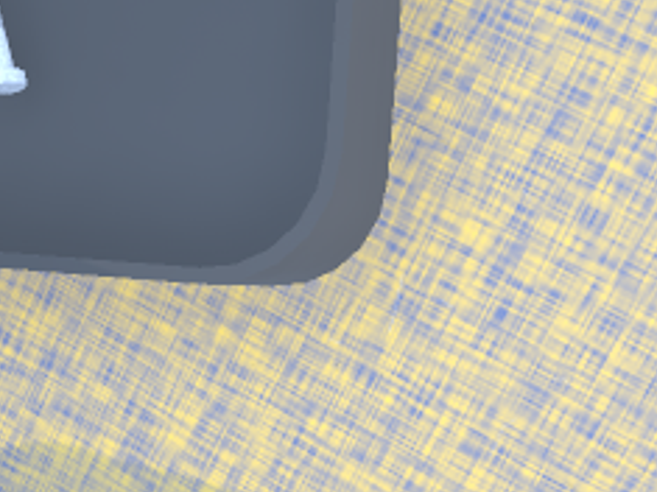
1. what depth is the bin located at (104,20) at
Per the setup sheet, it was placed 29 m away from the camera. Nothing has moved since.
That 29 m doesn't fit this picture. I'd estimate 29.3 cm.
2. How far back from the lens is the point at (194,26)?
28.5 cm
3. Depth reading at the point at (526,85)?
26.3 cm
